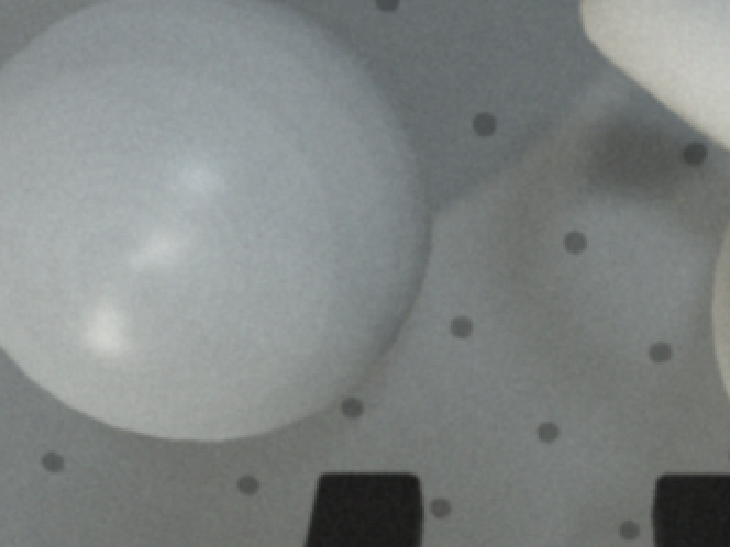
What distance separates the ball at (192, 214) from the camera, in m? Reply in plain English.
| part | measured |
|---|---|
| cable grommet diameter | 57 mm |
Looks like 0.101 m.
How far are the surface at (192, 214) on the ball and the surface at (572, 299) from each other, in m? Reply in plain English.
roughly 0.069 m
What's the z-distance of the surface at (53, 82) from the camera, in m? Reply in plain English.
Close to 0.107 m.
